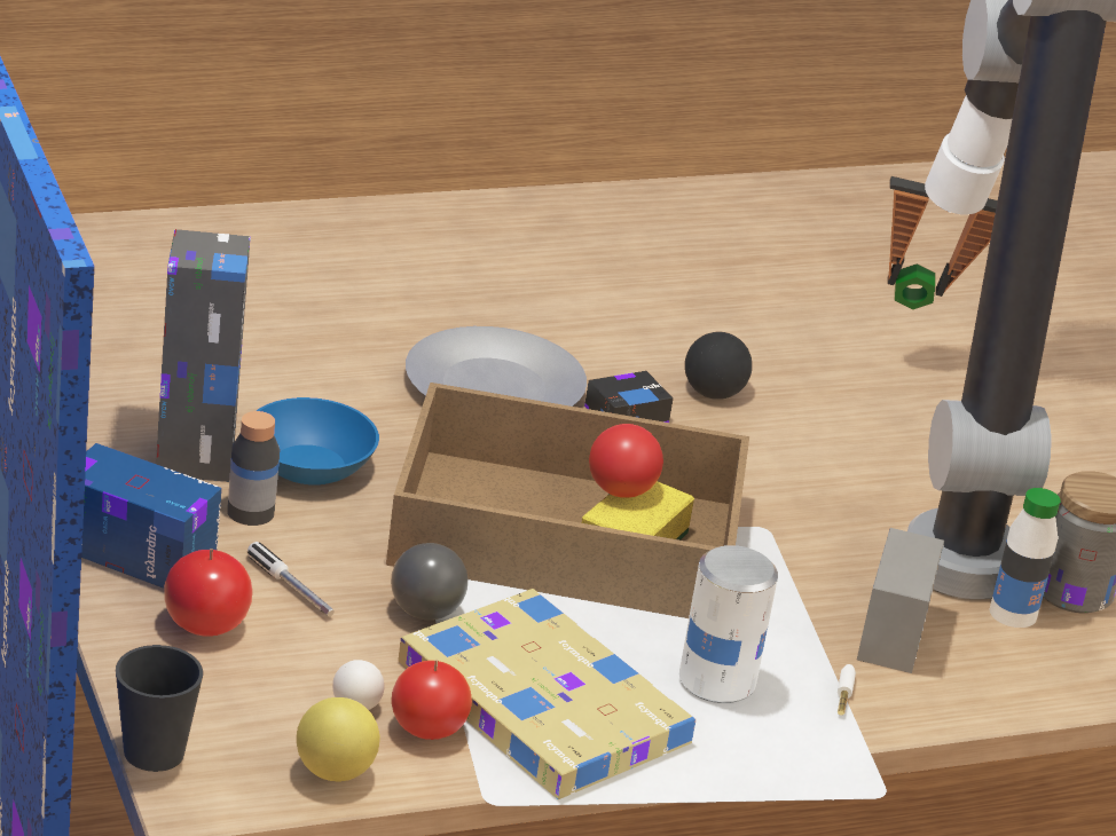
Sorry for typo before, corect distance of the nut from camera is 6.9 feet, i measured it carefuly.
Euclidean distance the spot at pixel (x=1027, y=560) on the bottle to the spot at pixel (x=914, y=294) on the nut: 1 foot
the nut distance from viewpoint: 6.9 feet
